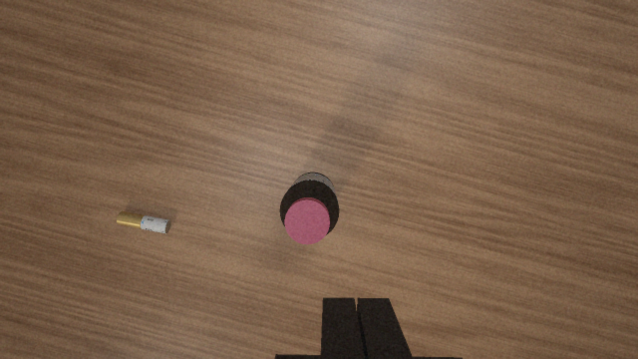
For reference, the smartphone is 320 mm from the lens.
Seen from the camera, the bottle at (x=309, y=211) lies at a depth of 247 mm.
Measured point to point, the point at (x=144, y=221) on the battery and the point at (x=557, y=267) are 429 mm apart.
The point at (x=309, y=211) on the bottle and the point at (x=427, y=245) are 192 mm apart.
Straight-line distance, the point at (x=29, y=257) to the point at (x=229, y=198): 223 mm.
